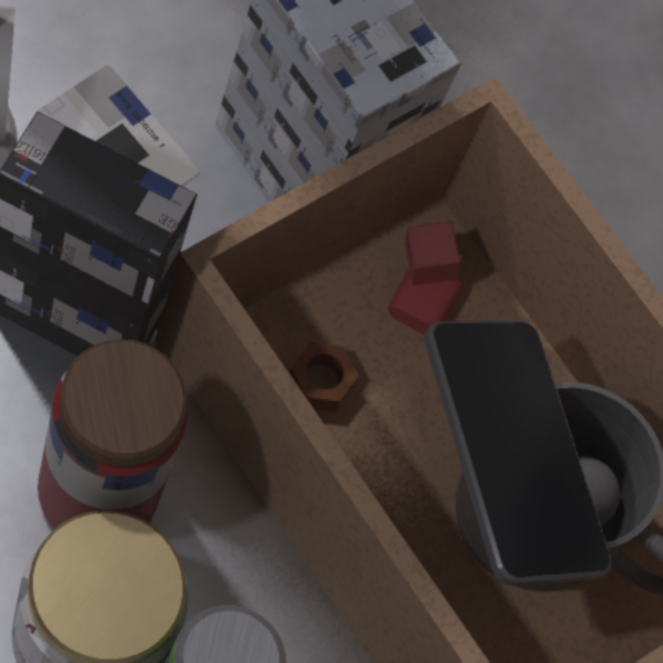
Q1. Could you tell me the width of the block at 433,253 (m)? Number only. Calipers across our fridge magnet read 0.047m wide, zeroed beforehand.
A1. 0.026

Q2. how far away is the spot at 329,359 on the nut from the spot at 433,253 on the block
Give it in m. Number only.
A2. 0.081

